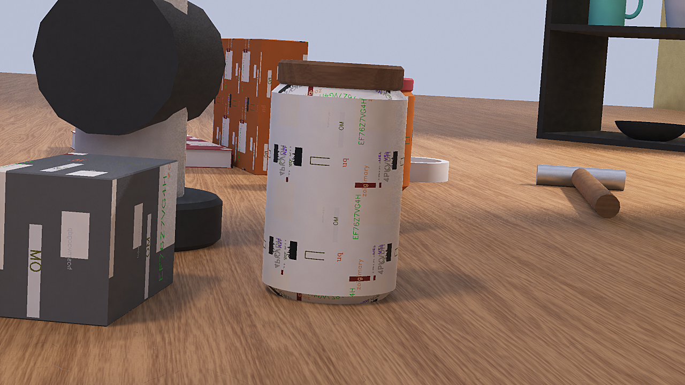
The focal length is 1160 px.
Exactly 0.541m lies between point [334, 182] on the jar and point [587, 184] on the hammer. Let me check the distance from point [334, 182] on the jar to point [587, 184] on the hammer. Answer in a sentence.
You said it's 0.541m.
